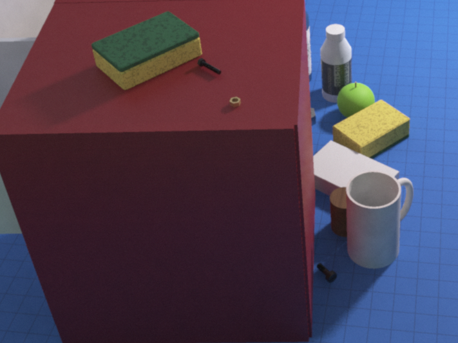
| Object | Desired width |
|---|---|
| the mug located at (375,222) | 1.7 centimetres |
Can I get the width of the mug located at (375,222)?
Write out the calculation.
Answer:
Depth ≈ 105.4 cm
Edge pixels: (346, 219), (402, 219)
Span in the image = 402 − 346 = 56 px
Focal length ≈ 830 px
True span = depth × span in the image ÷ focal length = 105.4 × 56 ÷ 830 = 7.1 cm
